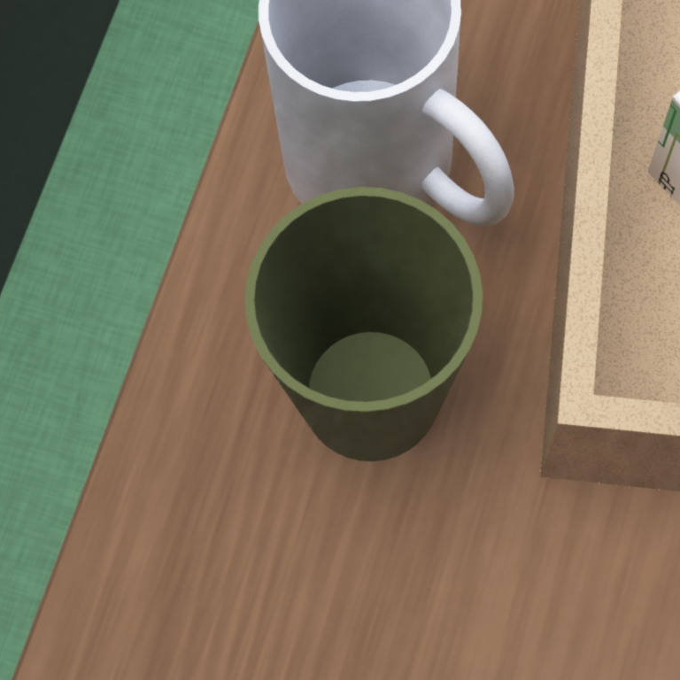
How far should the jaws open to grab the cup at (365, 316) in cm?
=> roughly 7.3 centimeters
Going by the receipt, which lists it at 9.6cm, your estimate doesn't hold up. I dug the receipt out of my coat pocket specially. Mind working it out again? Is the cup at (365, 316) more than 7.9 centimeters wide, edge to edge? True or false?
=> true
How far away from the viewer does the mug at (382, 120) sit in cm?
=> roughly 72.2 centimeters
